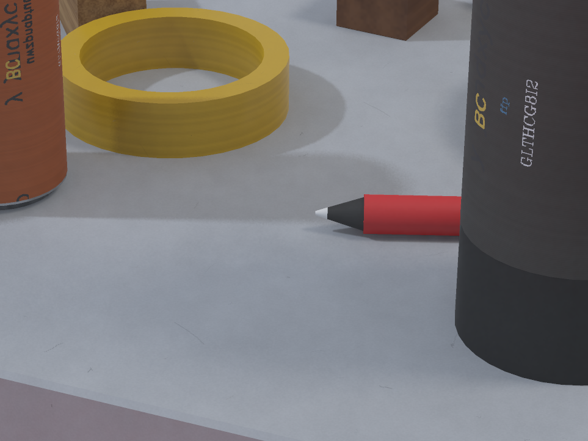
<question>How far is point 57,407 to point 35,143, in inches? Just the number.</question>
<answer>5</answer>
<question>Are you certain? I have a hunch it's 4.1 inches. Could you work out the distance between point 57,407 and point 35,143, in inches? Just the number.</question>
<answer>5</answer>
